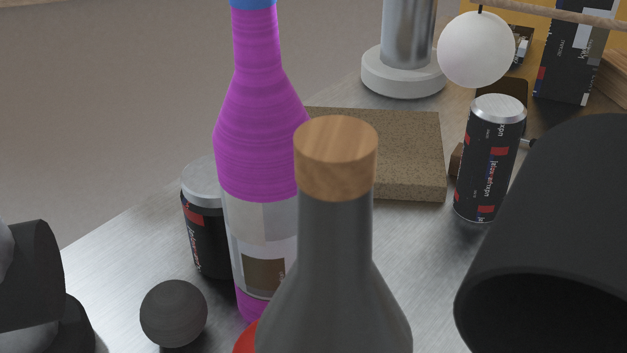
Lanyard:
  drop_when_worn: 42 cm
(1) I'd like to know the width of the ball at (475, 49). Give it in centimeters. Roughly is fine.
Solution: 5 cm
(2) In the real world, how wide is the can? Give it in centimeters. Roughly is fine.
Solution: 5 cm
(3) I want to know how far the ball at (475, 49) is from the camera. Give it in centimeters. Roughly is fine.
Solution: 39 cm
